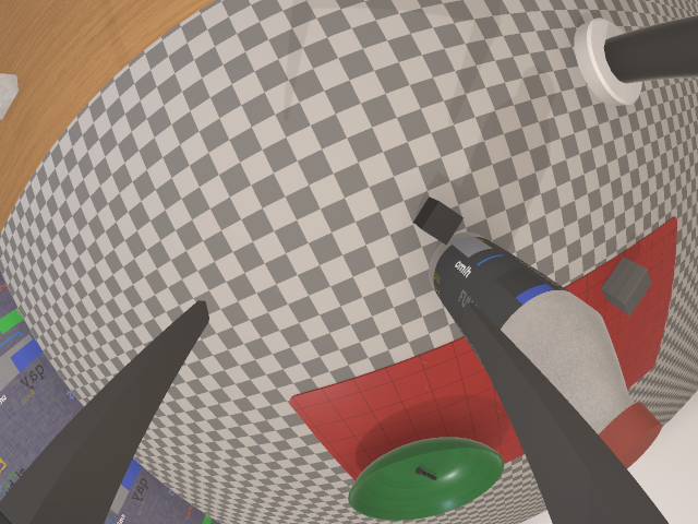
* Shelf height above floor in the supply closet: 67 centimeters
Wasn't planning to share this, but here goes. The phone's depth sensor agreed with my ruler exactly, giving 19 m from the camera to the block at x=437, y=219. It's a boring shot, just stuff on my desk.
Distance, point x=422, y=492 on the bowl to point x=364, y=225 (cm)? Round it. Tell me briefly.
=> Around 38 centimeters.
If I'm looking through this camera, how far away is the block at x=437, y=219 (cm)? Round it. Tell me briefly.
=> I think there's been a mix-up: it looks like 19 centimeters, not 19 m.
